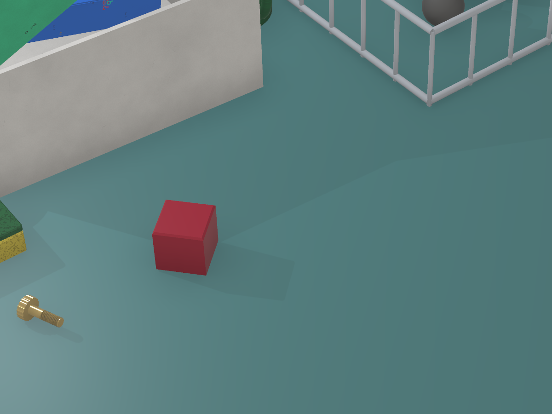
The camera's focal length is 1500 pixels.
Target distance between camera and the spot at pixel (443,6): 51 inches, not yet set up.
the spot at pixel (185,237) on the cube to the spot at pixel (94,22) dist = 11.6 inches
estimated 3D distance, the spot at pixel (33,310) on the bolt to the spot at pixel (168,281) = 4.2 inches
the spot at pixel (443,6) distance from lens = 54.3 inches
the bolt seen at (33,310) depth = 44.6 inches
